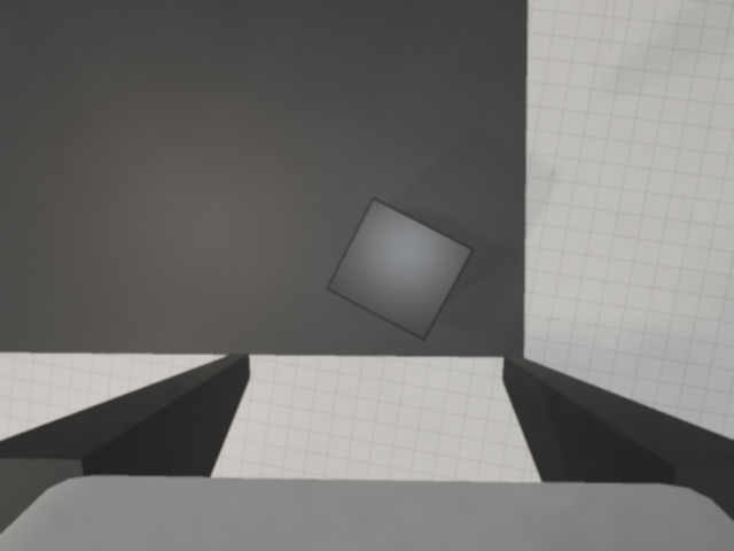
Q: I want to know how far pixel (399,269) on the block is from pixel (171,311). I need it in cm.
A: 16.4
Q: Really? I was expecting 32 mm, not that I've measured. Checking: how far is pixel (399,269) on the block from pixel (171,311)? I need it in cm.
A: 16.4
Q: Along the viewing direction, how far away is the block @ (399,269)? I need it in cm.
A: 22.4
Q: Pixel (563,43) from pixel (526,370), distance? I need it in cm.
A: 24.1
